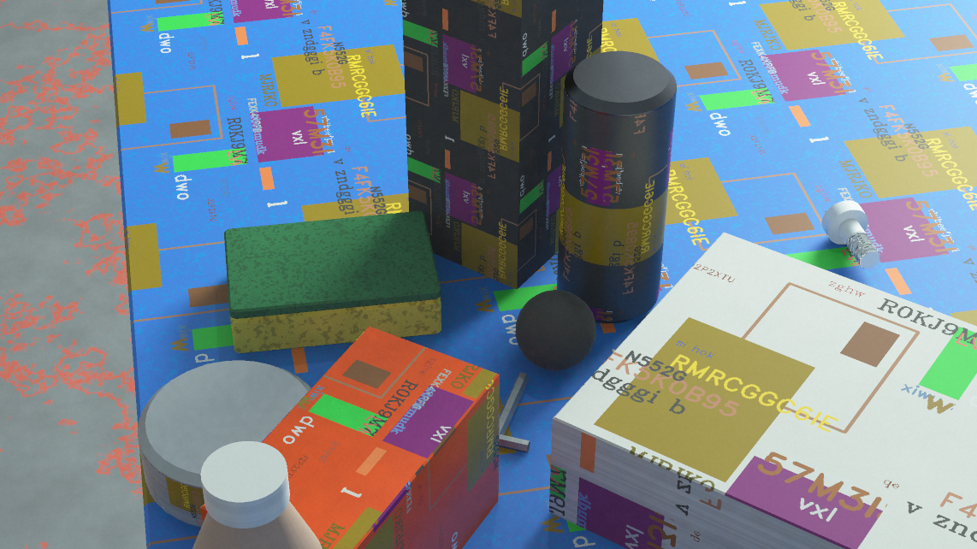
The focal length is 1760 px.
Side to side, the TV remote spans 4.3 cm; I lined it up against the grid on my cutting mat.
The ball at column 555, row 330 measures 3.9 cm across.
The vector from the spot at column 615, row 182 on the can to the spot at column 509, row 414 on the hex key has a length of 12.2 cm.
